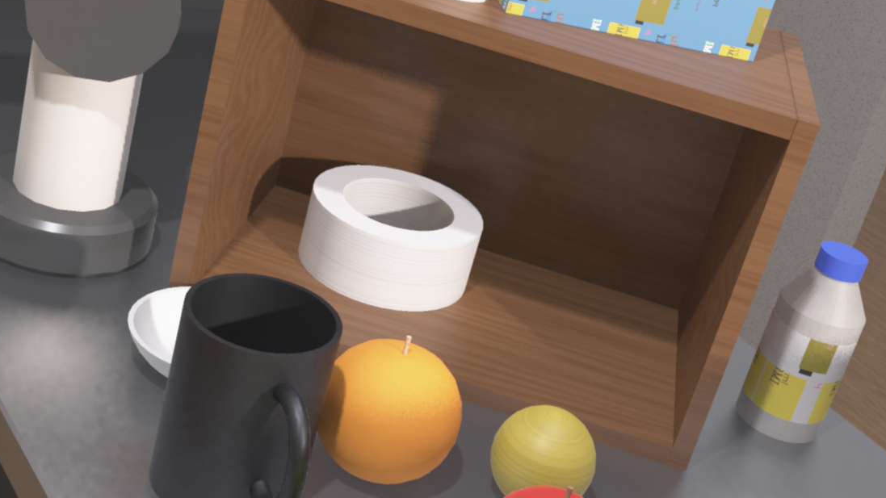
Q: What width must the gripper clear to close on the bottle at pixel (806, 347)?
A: 2.1 inches
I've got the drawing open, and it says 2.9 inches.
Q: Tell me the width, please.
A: 2.9 inches
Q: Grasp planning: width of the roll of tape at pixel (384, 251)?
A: 6 inches
